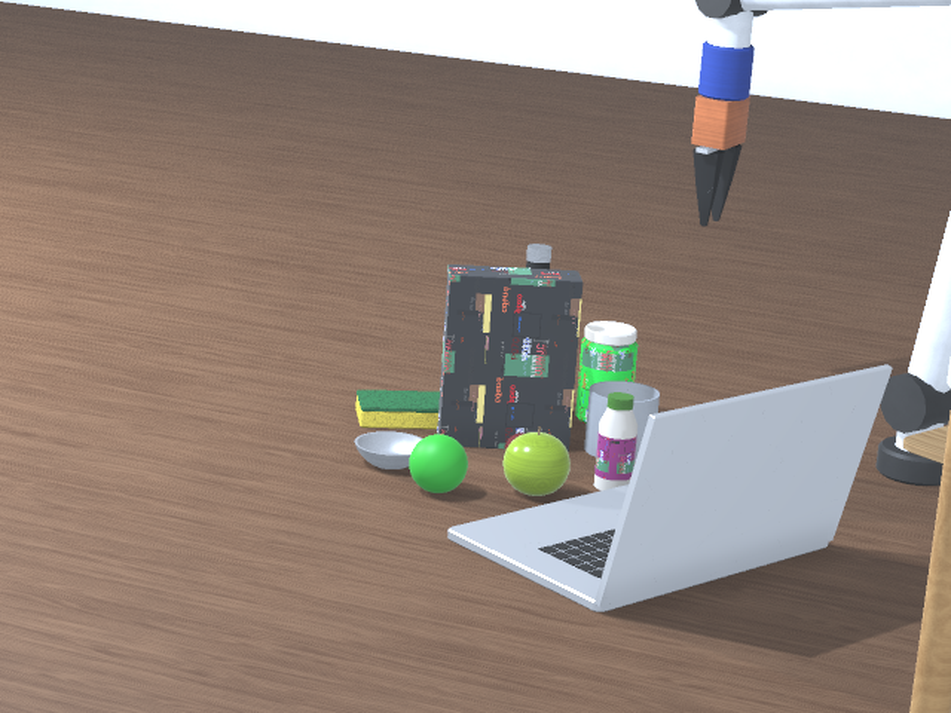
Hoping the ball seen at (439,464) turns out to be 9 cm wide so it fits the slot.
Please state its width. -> Approx. 7 cm
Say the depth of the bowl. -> Approx. 256 cm
